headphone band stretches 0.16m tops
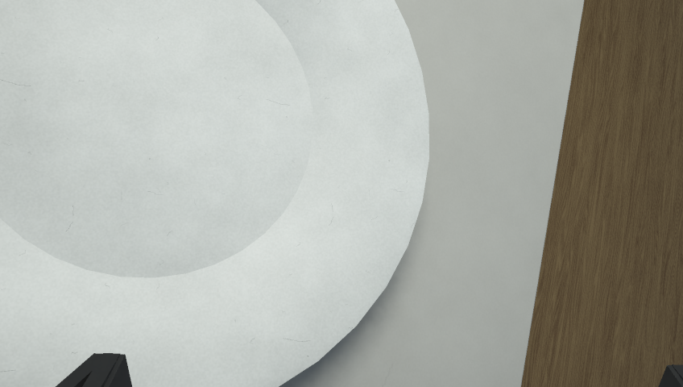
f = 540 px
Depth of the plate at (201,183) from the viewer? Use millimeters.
179 millimetres, roughly.
